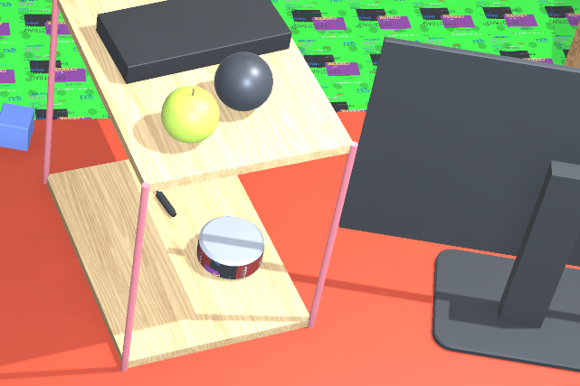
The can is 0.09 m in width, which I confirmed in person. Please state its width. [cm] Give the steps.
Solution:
Physical size: about 9.0 cm (from the question)
No estimate is needed, so the answer is 9.0 cm.
